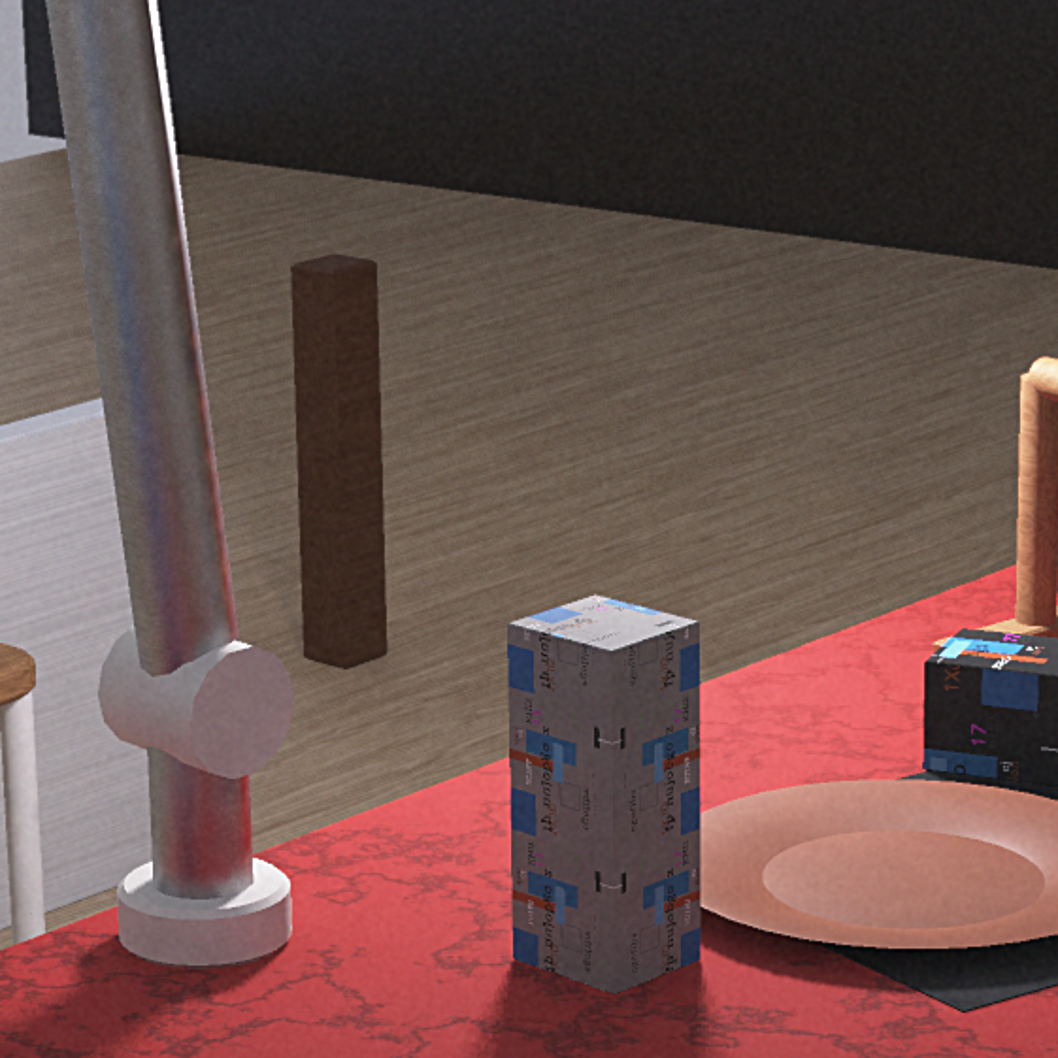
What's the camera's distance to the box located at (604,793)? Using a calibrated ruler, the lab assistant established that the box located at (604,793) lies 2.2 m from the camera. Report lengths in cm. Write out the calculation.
Distance from the camera ≈ 220.0 cm (from the question)
So the depth is 220.0 cm.
